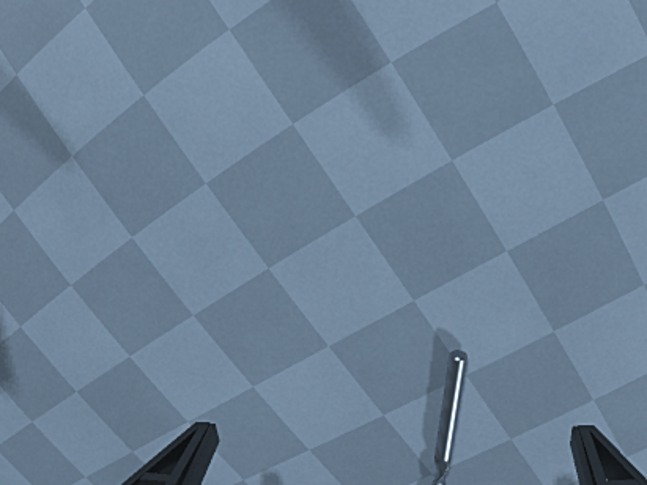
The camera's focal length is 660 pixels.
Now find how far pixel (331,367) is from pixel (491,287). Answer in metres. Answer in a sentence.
Measured point to point, pixel (491,287) and pixel (331,367) are 0.04 meters apart.

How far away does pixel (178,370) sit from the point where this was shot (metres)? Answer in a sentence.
In camera coordinates, pixel (178,370) has a depth of 0.15 meters.

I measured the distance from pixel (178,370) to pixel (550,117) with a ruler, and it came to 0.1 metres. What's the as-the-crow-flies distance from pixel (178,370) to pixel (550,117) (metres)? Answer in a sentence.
The distance from pixel (178,370) to pixel (550,117) is 0.1 meters.

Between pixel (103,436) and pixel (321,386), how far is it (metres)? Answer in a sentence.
As the crow flies, pixel (321,386) to pixel (103,436) is 0.065 meters.

